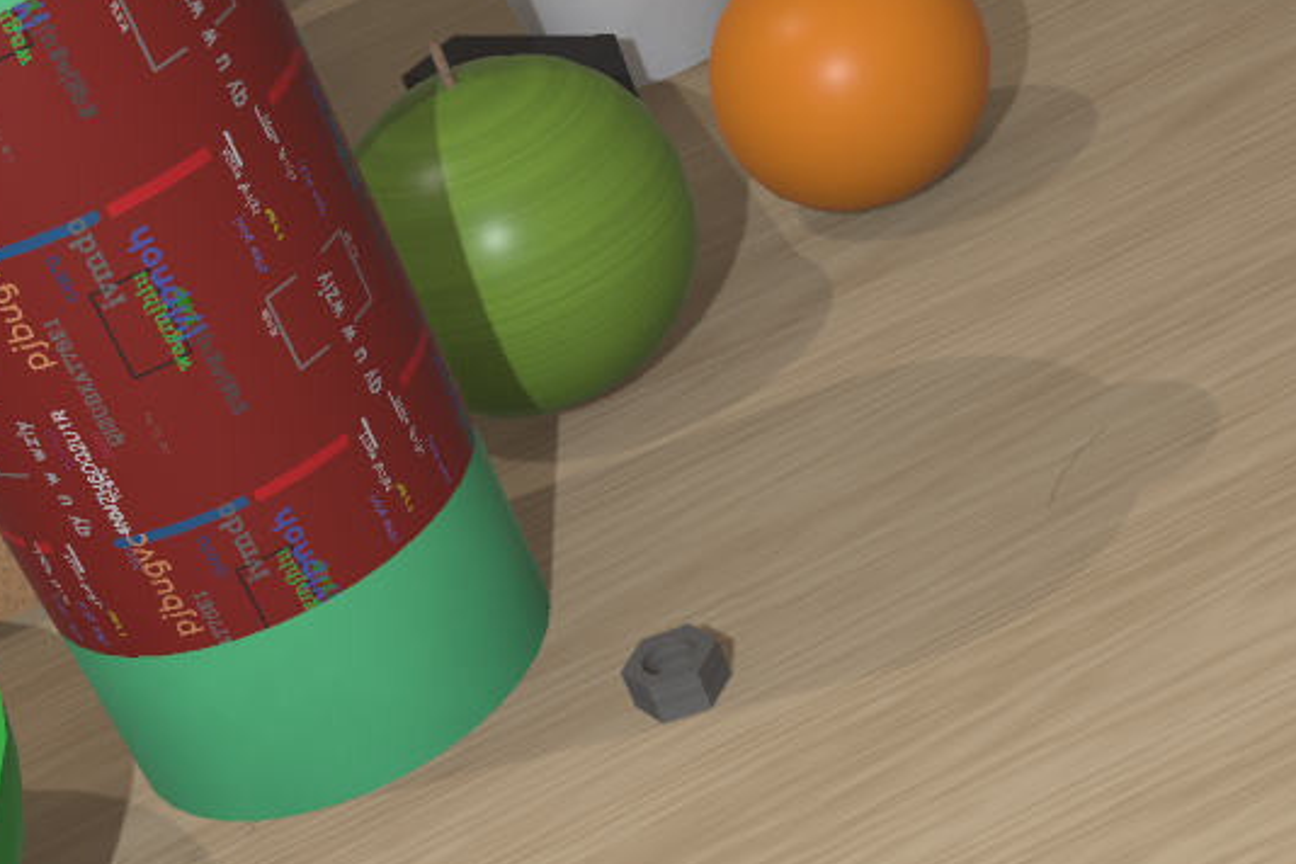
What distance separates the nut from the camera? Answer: 47 cm
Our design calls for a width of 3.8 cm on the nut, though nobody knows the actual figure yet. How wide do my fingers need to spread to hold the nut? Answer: 1.8 cm
